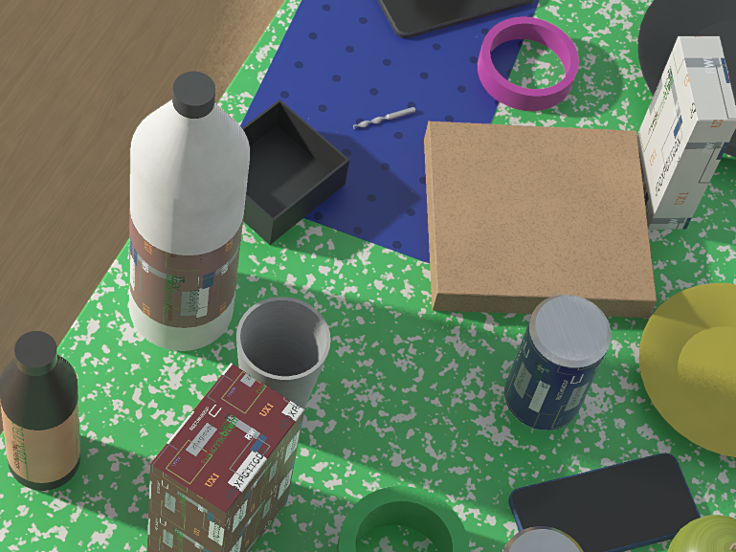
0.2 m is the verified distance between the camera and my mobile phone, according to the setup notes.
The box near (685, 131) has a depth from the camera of 1.6 m.
